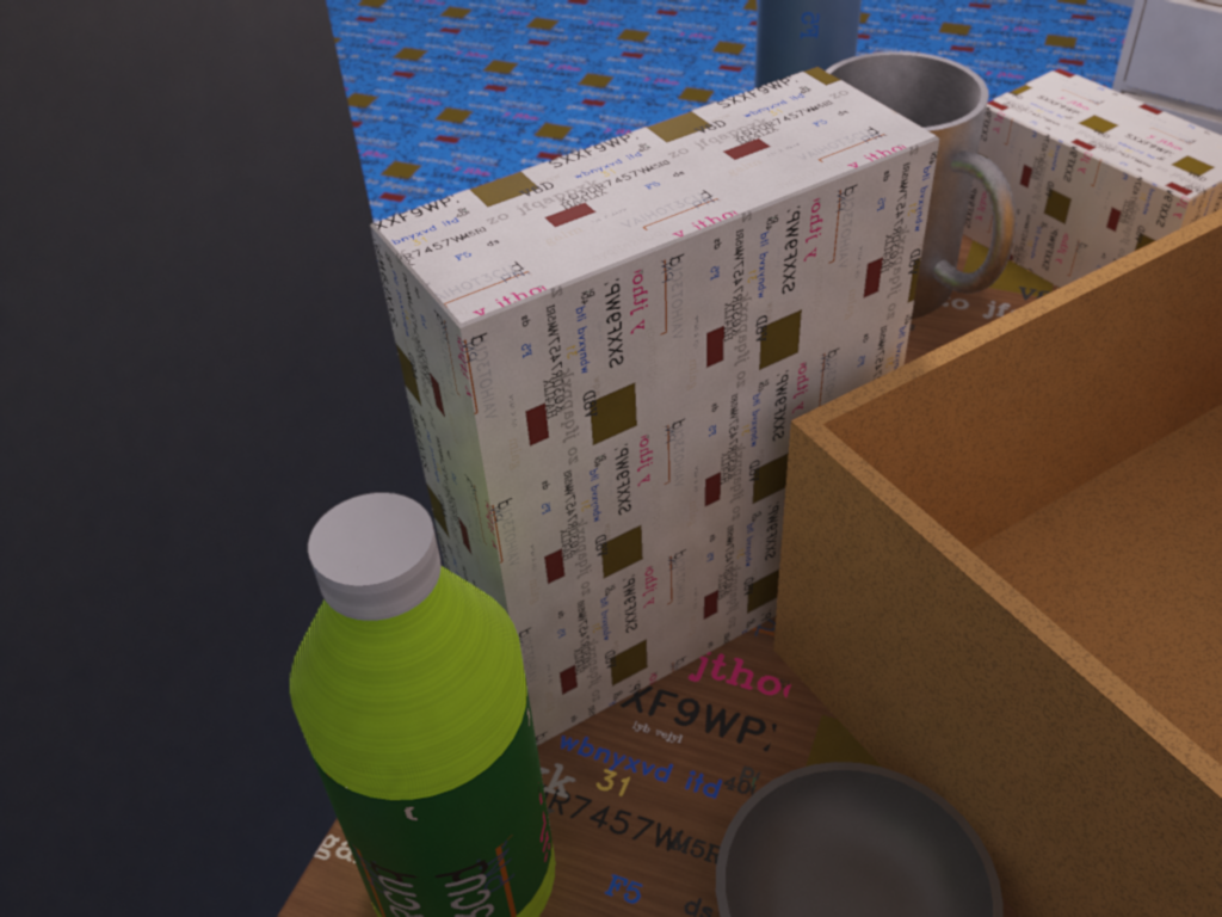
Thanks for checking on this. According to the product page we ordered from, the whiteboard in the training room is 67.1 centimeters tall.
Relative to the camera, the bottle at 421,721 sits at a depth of 30 centimeters.
